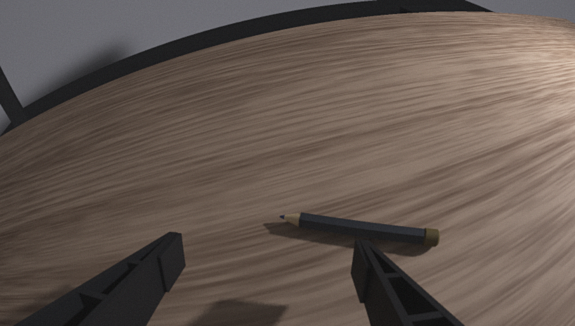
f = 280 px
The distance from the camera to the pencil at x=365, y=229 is 14.4 centimetres.
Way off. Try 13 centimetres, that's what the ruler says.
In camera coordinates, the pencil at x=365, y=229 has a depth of 13 centimetres.
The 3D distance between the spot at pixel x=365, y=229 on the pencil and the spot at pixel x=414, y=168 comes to 6 centimetres.
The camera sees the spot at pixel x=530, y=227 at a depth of 11.6 centimetres.
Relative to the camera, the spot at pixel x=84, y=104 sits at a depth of 33.3 centimetres.
